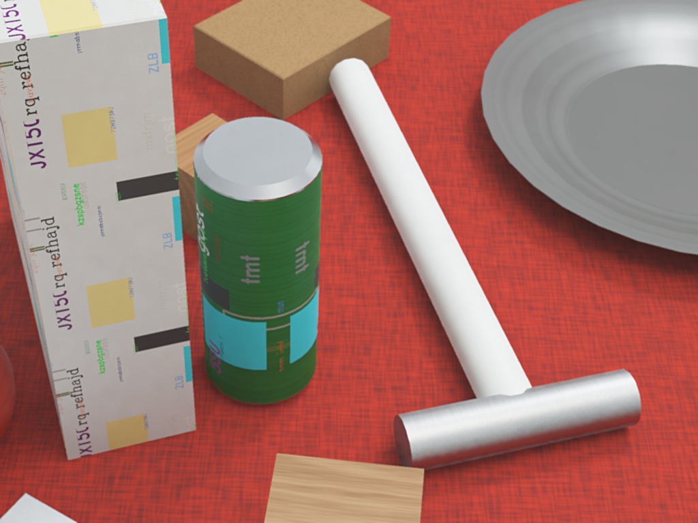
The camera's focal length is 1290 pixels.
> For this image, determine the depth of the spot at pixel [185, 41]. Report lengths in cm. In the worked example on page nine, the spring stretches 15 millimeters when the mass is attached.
82.2 cm
